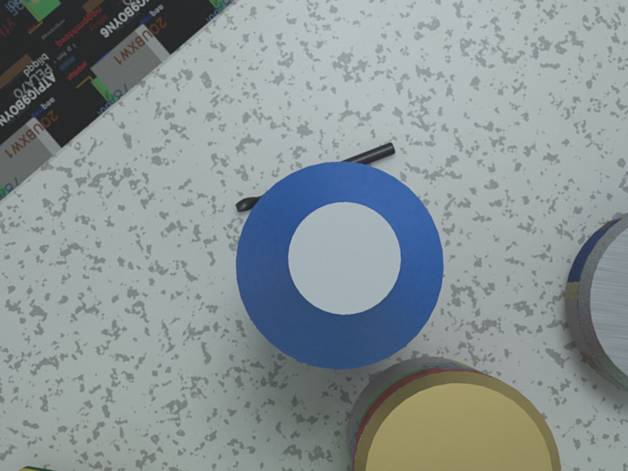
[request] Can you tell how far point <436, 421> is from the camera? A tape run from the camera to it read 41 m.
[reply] It looks closer to 41.1 cm, so I'd double-check that 41 m.
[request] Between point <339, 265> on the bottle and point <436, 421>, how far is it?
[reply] Just about 12.2 cm.
